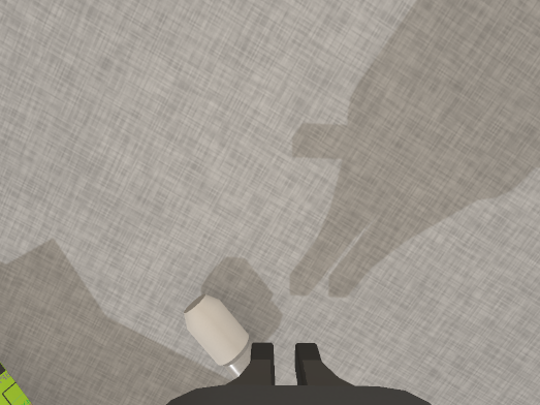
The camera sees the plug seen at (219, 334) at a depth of 14 cm.
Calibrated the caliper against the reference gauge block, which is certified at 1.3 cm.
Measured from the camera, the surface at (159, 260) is 15 cm away.
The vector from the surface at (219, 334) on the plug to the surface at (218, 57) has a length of 13 cm.
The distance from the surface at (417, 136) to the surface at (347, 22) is 6 cm.
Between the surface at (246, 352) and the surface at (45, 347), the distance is 11 cm.
